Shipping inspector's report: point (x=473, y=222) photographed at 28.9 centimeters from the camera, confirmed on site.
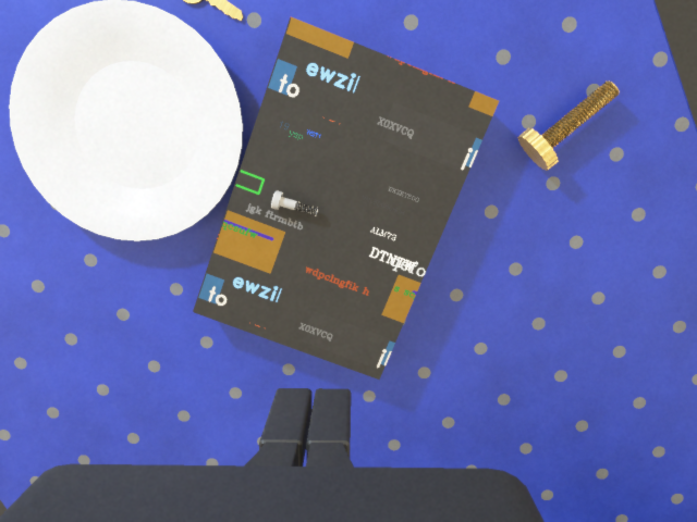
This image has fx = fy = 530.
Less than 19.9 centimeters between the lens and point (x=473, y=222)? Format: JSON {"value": false}
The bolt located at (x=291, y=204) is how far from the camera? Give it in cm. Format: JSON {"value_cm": 25.9}
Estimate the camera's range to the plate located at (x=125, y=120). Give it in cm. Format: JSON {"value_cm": 27.7}
